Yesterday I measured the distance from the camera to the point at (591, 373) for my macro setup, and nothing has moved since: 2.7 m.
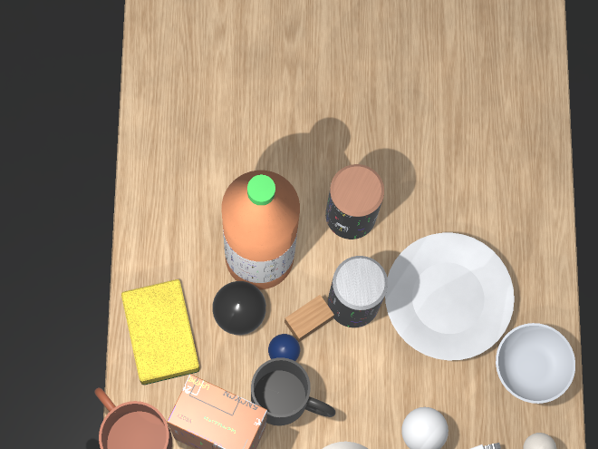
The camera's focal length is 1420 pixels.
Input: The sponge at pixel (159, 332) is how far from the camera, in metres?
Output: It's 1.75 m away.
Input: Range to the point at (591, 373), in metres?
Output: Using the given value, 2.7 m.
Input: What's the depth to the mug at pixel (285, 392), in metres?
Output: Depth: 1.77 m.
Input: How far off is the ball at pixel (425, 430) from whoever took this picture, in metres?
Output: 1.71 m from the camera.
